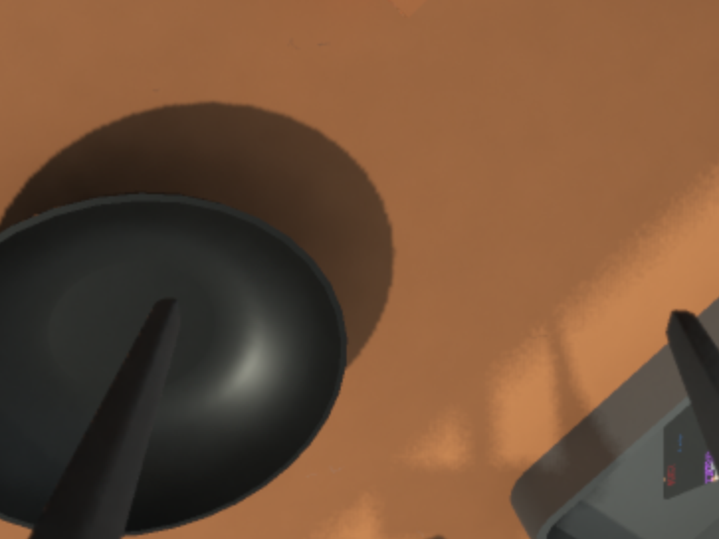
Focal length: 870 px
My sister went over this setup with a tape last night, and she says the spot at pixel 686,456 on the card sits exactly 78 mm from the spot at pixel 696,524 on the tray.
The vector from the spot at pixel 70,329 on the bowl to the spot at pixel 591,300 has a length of 272 mm.
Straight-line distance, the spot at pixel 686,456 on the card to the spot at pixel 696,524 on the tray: 78 mm.
